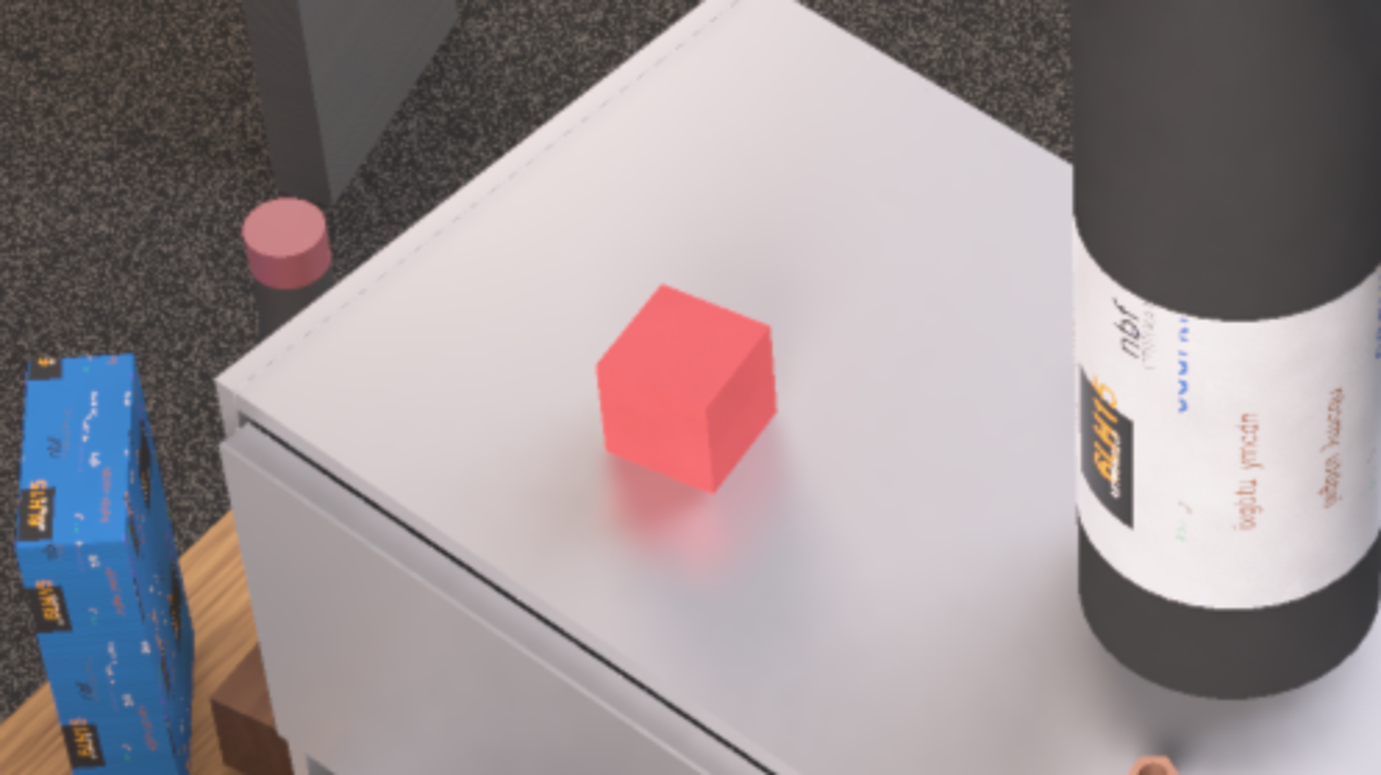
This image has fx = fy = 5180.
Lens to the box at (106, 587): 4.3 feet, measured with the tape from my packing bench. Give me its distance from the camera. 4.3 feet
